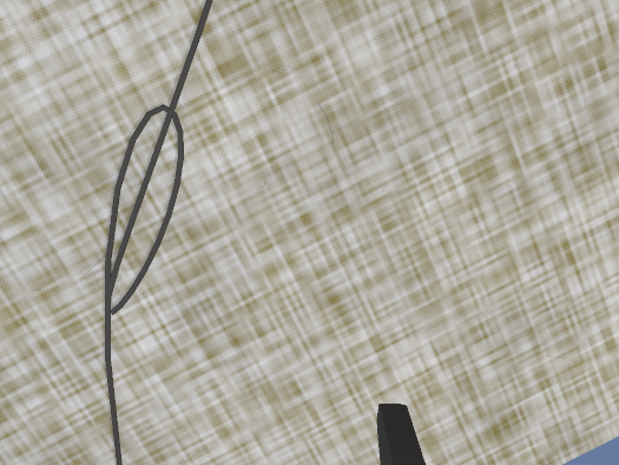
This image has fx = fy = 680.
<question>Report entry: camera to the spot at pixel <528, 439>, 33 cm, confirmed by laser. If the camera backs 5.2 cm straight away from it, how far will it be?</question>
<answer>38.2 cm</answer>
